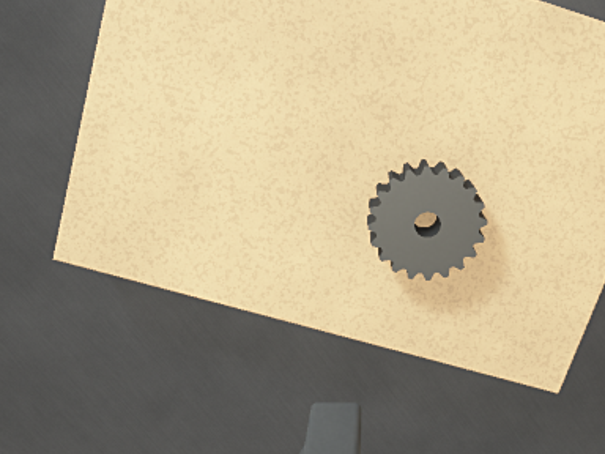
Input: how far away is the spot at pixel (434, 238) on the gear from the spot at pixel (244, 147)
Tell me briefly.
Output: About 9.4 cm.
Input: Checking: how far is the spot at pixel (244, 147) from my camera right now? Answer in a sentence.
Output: The camera is 28.5 cm from the spot at pixel (244, 147).
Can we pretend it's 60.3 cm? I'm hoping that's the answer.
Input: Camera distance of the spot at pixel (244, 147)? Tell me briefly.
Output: 28.5 cm, roughly.
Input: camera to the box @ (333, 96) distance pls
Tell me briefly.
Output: Approximately 27.4 cm.
